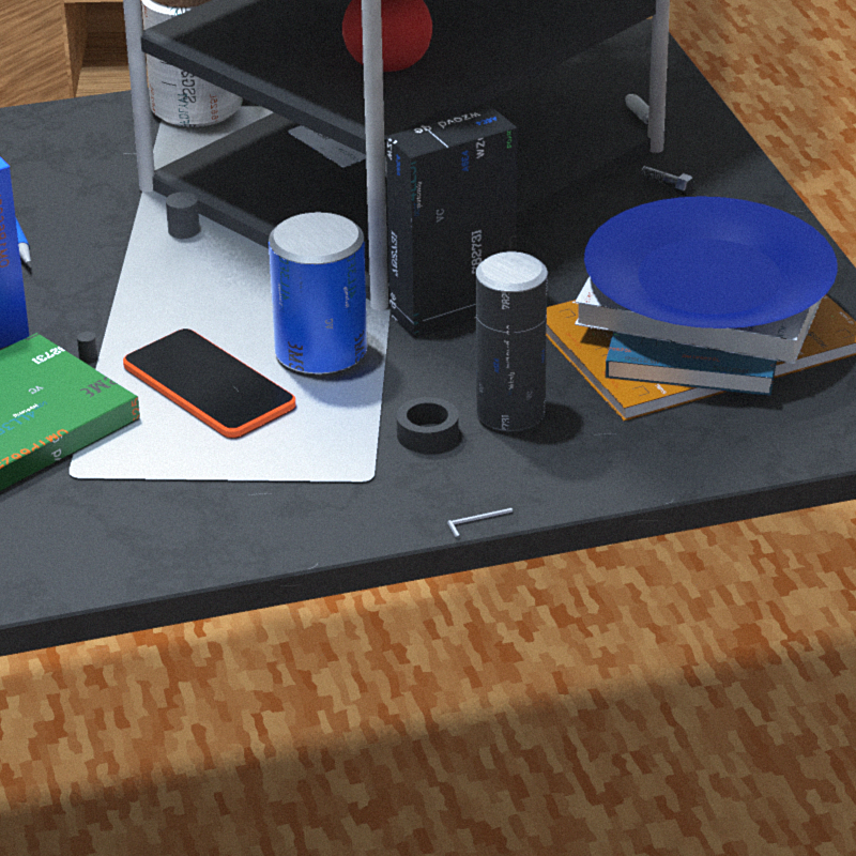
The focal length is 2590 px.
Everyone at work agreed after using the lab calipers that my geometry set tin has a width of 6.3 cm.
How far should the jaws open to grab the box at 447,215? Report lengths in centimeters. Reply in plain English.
That'd be about 10 centimeters.
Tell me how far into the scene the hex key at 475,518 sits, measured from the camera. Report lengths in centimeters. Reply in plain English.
I'd say 189 centimeters.
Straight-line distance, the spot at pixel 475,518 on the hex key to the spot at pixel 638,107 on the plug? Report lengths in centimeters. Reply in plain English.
Approximately 63 centimeters.
